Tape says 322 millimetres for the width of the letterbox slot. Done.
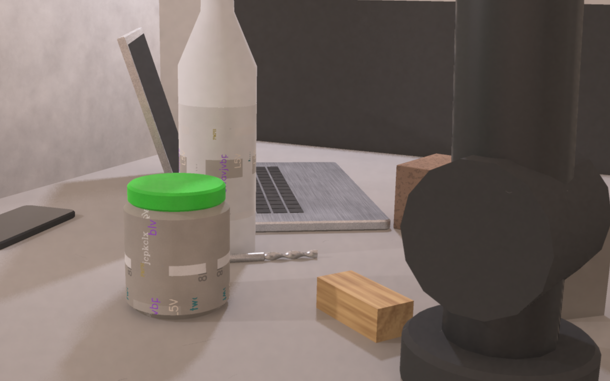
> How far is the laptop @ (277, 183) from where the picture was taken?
It's roughly 1046 millimetres from the lens.
